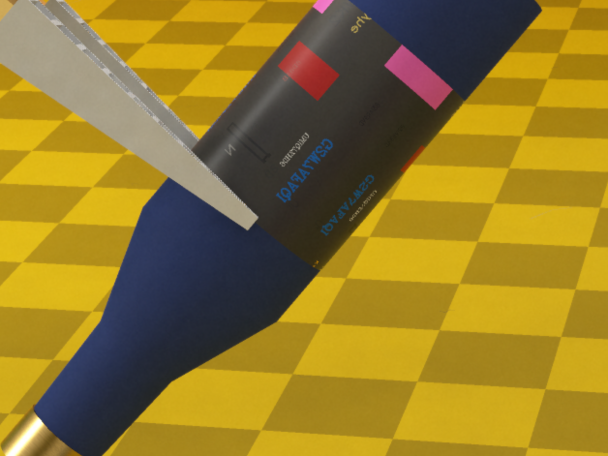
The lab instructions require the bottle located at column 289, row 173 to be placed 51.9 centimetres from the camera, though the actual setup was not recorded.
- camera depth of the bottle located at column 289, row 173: 70.9 centimetres
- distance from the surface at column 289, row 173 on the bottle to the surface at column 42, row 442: 12.4 centimetres
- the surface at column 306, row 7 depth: 150.1 centimetres
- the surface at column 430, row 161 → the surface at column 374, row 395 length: 29.7 centimetres
